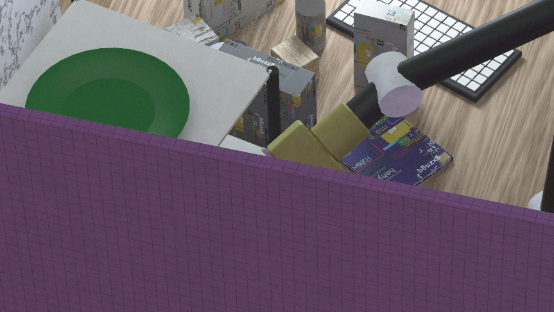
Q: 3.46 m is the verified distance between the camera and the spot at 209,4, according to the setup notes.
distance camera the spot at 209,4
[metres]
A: 3.46
